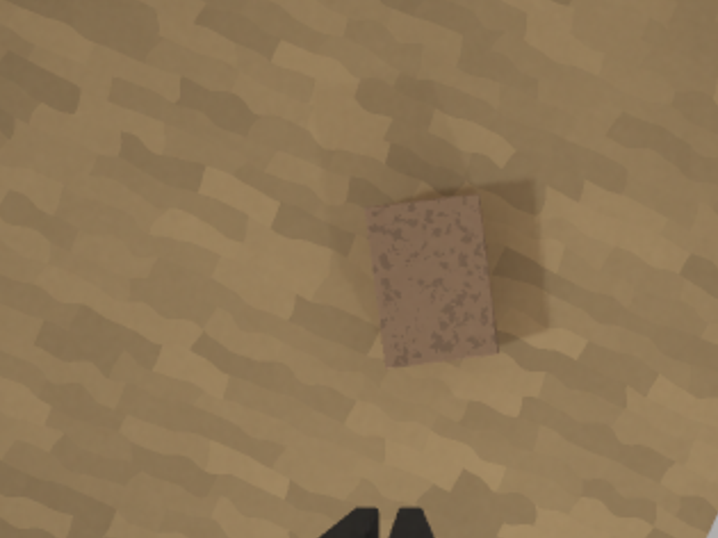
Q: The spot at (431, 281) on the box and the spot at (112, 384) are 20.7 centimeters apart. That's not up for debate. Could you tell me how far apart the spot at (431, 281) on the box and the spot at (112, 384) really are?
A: 20.7 centimeters
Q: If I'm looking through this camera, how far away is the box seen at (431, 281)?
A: about 40.3 centimeters
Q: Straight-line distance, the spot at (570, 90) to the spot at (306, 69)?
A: about 15.9 centimeters
